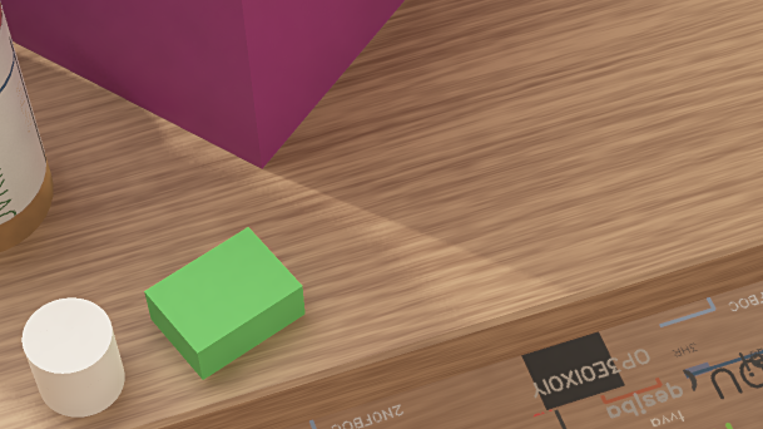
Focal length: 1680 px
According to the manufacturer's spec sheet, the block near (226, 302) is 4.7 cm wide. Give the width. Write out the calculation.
True size = 4.7 cm (given)
So the width is 4.7 cm.
